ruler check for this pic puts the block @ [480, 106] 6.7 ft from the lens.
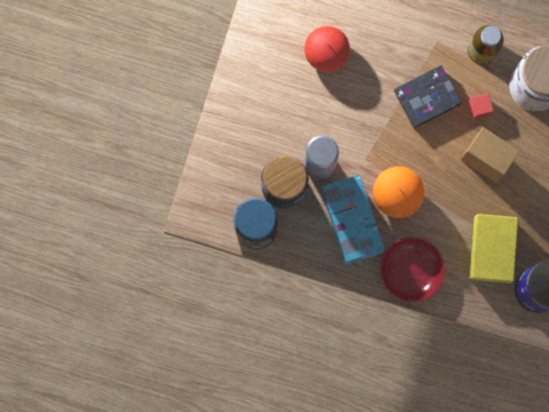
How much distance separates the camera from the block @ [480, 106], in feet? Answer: 6.7 ft
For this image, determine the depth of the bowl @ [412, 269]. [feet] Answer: about 6.7 ft
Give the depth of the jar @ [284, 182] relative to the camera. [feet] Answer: about 6.5 ft
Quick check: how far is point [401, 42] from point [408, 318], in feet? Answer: about 2.4 ft
